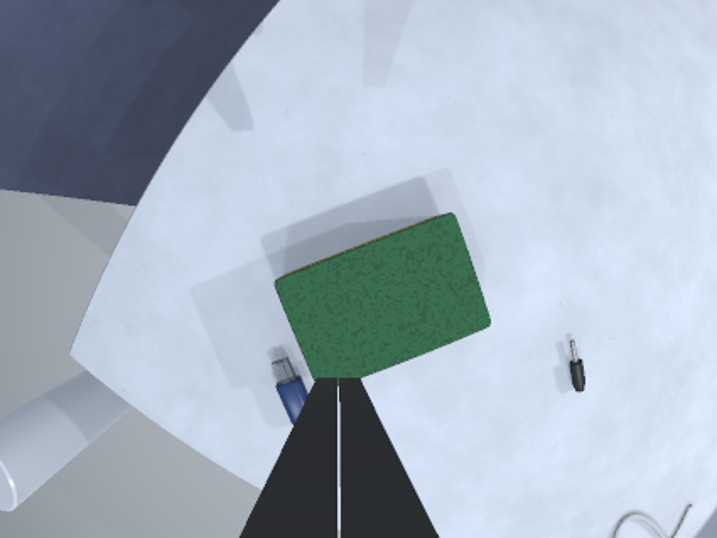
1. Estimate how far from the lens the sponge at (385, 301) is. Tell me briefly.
The sponge at (385, 301) sits 0.231 metres from the camera.
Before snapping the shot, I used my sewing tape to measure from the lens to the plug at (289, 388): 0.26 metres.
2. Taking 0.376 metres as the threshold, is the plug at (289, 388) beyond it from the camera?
no
